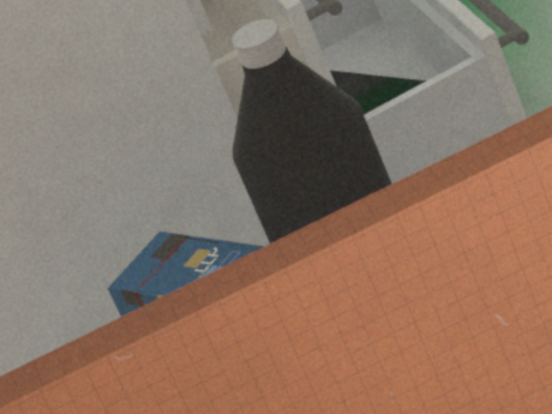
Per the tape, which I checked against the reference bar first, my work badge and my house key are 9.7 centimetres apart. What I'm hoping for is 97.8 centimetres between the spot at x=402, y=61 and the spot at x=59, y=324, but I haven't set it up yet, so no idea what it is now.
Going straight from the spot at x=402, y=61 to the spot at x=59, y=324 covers 39.2 centimetres.
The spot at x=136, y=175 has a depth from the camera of 211.6 centimetres.
